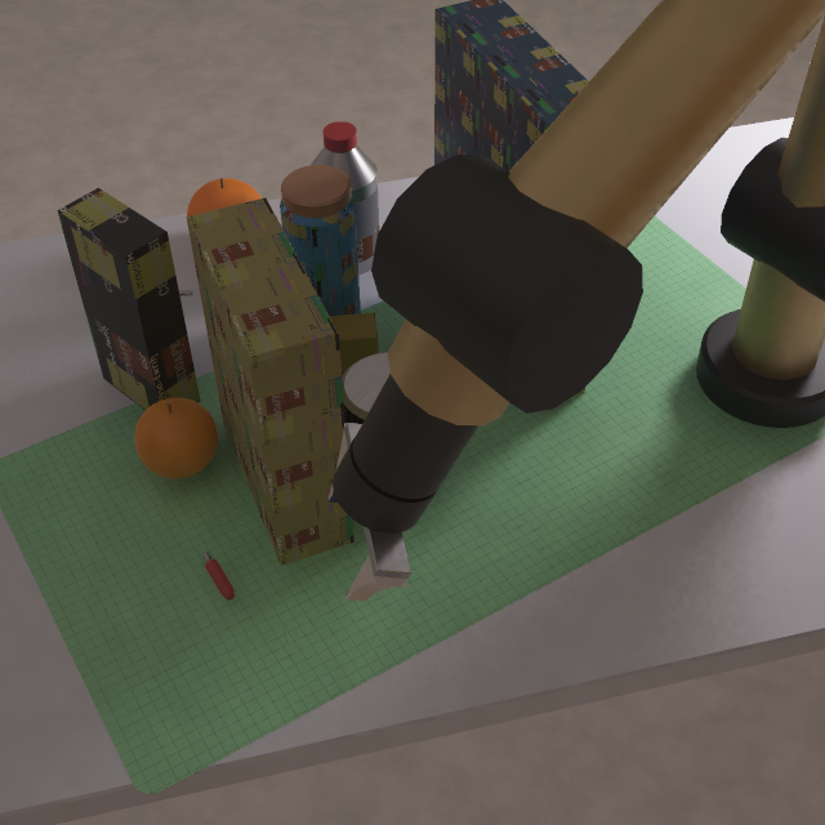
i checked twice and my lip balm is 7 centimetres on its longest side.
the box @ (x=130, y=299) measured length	17 centimetres
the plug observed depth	89 centimetres
